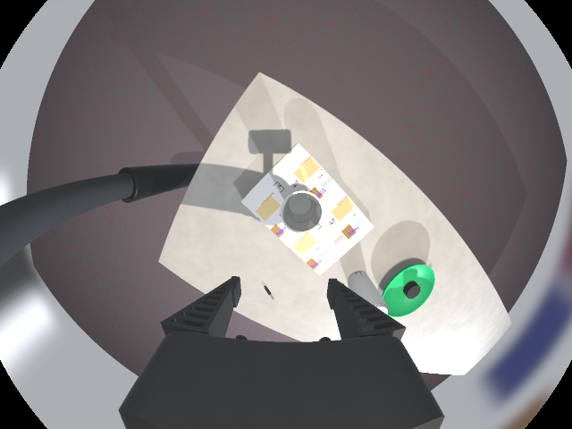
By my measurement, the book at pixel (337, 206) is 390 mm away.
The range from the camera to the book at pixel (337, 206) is 390 mm.
